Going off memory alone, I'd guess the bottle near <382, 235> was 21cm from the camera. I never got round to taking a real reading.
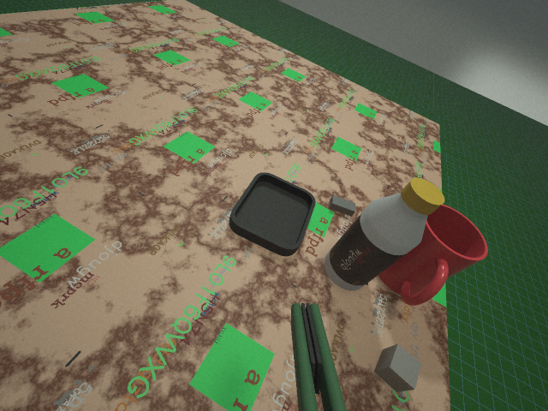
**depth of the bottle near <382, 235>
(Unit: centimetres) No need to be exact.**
about 22cm

